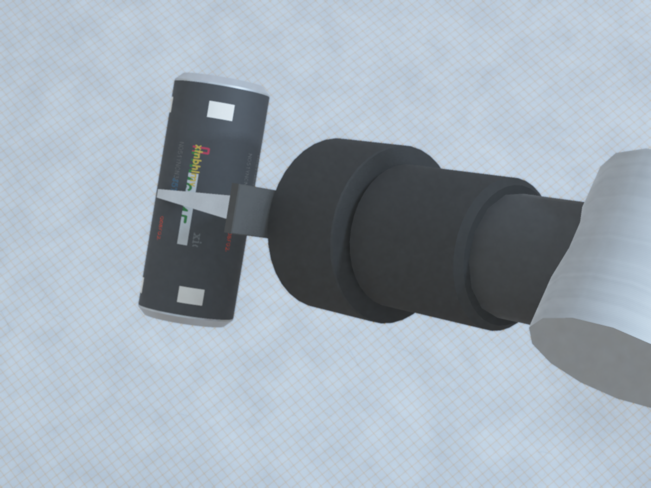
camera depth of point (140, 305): 28 inches
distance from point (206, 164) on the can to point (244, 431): 38 inches
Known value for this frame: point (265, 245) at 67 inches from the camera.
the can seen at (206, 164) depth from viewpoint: 27 inches
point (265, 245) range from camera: 67 inches
